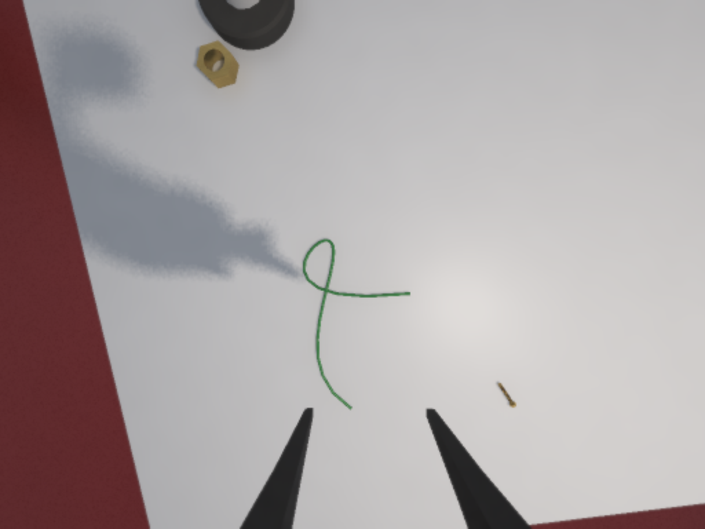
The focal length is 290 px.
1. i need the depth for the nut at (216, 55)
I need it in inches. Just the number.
11.3
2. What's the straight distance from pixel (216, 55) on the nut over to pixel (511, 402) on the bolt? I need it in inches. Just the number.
18.7
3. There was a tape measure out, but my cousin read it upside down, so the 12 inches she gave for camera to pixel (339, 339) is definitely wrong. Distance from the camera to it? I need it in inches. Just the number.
12.5
